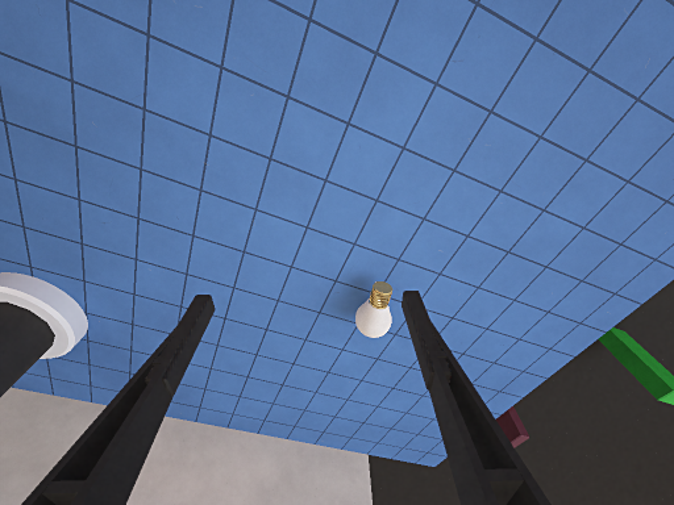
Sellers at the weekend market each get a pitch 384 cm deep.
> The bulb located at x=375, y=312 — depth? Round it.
24 cm
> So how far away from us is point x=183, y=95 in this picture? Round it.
18 cm
